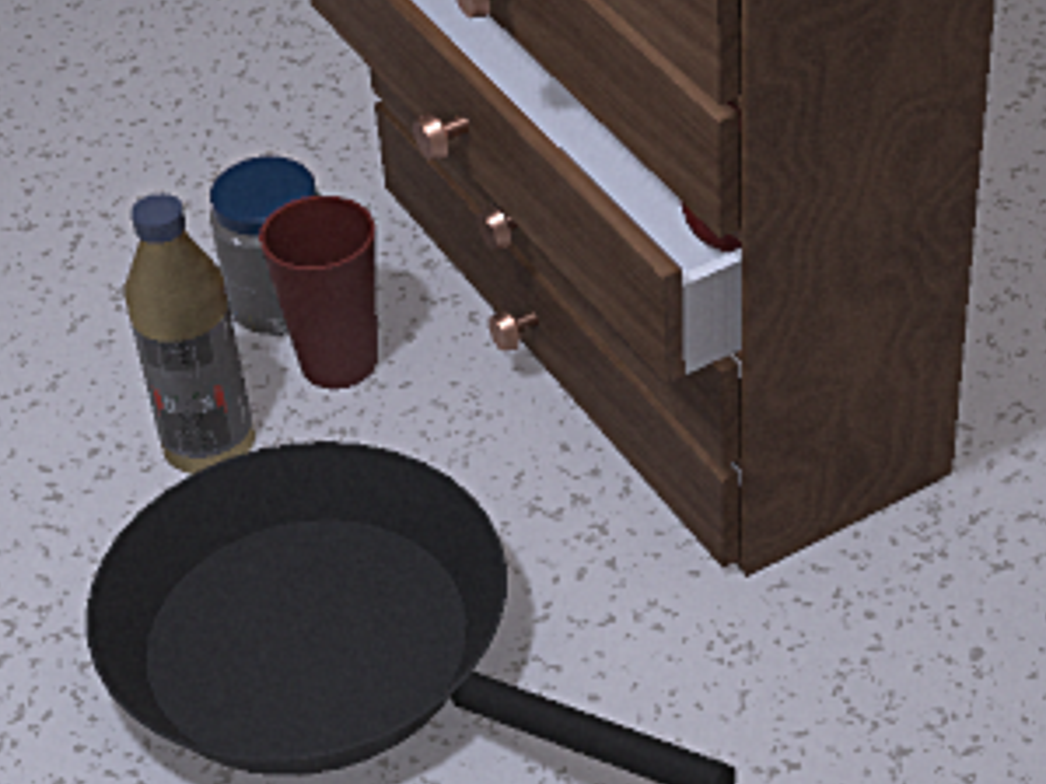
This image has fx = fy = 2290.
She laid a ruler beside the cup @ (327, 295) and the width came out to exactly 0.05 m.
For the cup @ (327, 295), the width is 0.05 m.
